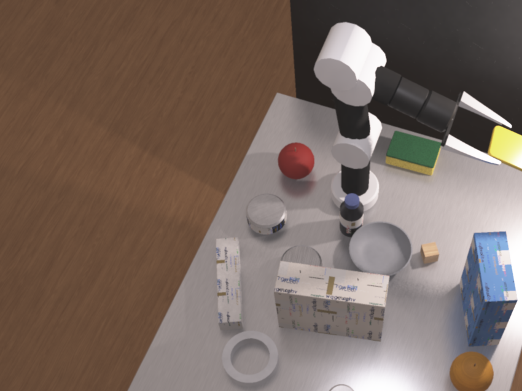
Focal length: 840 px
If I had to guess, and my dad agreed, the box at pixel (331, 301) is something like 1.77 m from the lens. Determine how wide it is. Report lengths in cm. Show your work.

Depth ≈ 153.2 cm
Edge pixels: (274, 292), (384, 308)
Span in pixels = √((384 − 274)² + (308 − 292)²) = 111 px
Actual span = depth × span in pixels / focal length = 153.2 × 111 / 840 = 20.2 cm
